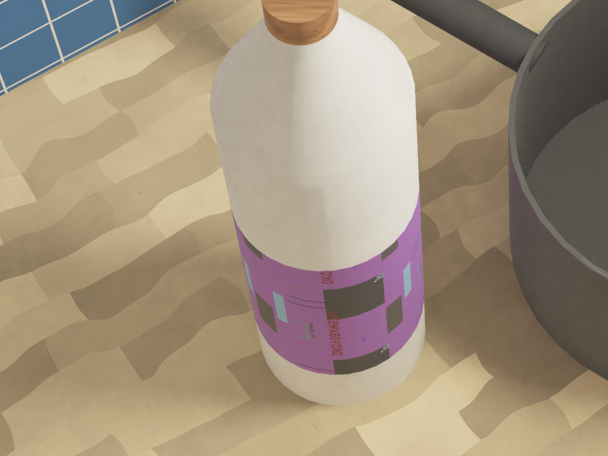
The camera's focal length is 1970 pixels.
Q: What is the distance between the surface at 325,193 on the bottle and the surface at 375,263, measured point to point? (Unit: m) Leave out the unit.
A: 0.08
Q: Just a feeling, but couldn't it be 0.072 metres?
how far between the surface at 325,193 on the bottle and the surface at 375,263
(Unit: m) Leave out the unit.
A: 0.08
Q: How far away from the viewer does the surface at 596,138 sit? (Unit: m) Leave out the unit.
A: 1.086
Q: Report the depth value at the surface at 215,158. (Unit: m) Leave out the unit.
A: 1.102
